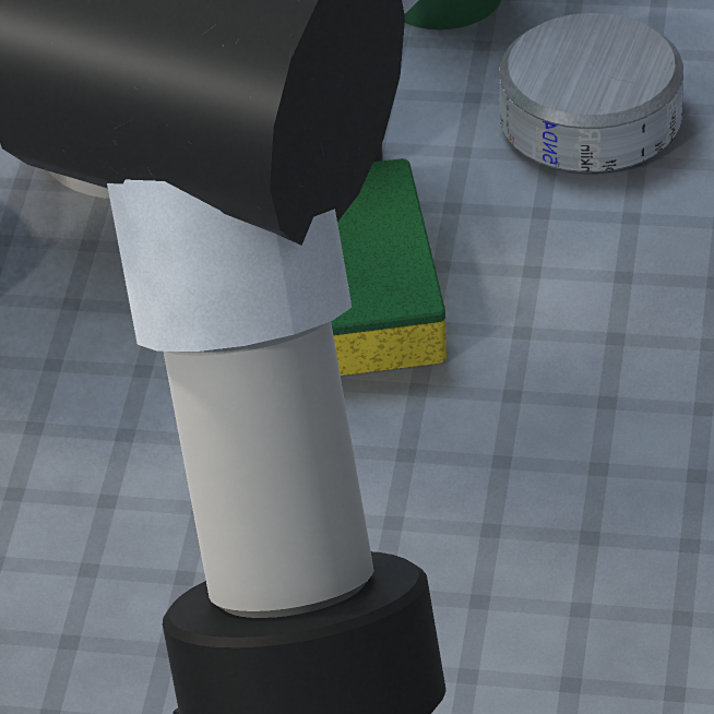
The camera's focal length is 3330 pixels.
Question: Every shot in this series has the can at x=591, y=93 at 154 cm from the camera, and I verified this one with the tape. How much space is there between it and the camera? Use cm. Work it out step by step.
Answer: Distance from the camera = 154.0 cm (from the question)
Answer: 154.0 cm
